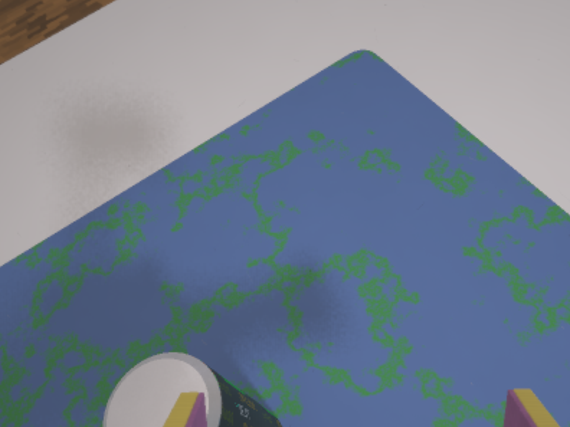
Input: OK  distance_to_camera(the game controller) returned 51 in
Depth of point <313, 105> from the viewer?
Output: The depth is 18.5 in.
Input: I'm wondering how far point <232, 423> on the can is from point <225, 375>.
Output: It's about 5.2 in.
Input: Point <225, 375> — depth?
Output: That's 13.7 in.
